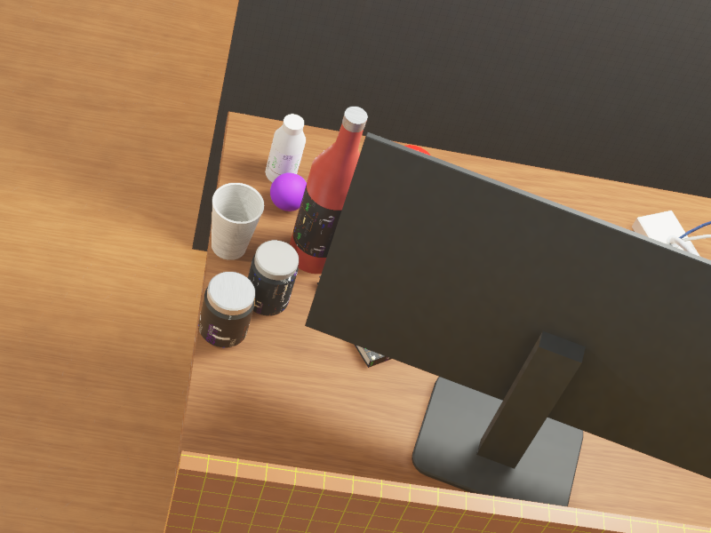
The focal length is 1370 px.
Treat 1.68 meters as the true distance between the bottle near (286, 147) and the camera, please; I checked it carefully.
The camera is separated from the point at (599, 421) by 1.47 meters.
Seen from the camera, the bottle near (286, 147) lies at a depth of 1.68 meters.
